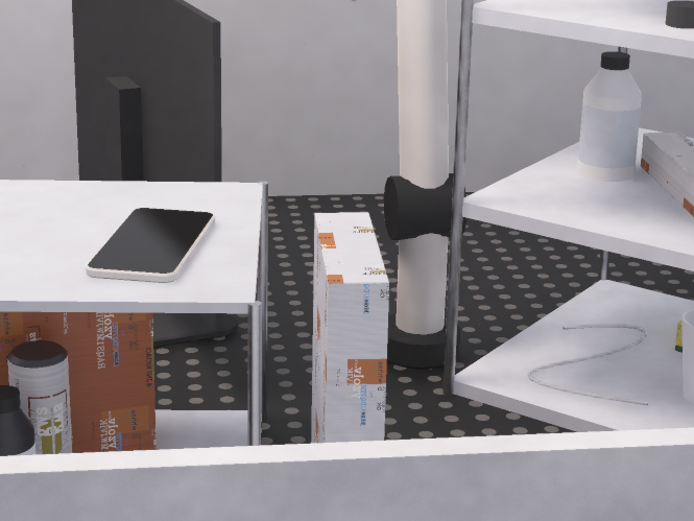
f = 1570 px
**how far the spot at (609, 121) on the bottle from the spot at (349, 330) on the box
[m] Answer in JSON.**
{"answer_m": 0.5}

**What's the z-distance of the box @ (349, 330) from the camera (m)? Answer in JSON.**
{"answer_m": 1.28}

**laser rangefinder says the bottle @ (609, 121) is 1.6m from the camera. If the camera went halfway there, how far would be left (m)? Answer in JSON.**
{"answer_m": 0.8}

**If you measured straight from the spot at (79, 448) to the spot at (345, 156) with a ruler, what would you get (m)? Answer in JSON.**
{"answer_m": 0.86}

